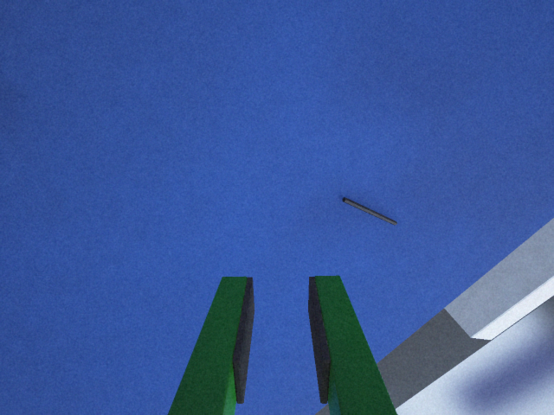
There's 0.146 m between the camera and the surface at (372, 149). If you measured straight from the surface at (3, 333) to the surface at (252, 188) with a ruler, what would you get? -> I get 0.147 m.
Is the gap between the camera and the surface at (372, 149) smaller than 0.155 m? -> yes
